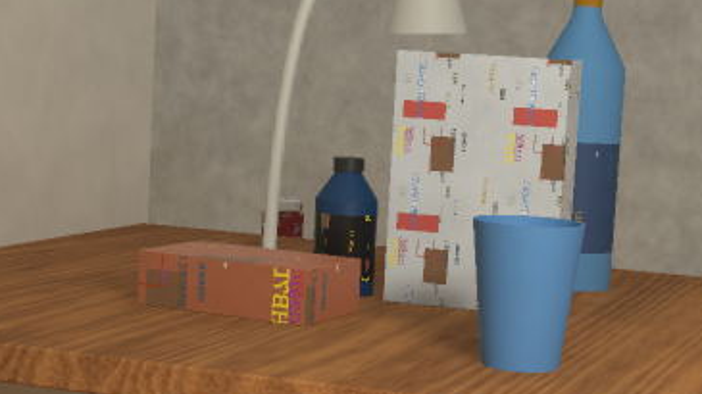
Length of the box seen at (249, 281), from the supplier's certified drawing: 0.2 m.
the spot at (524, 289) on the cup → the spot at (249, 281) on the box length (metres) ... 0.3
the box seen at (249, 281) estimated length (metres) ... 0.2
